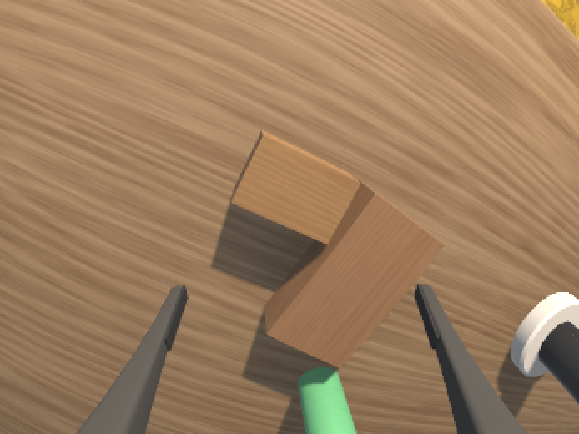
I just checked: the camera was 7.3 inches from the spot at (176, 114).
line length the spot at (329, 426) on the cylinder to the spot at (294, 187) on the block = 5.7 inches
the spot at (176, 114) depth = 7.3 inches
